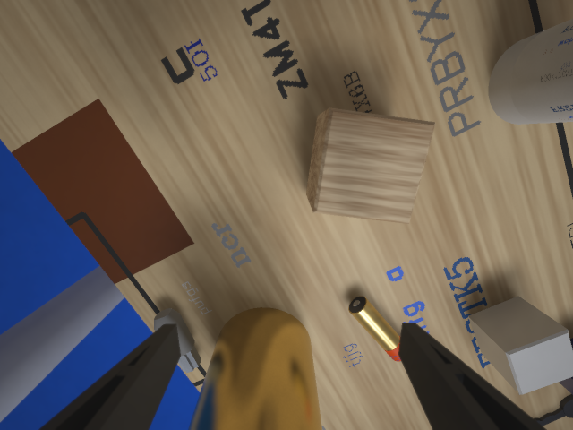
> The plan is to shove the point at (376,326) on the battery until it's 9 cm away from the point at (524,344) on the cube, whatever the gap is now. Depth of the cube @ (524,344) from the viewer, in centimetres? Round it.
about 15 cm
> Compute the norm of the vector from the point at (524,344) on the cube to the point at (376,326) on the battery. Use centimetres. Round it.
about 8 cm
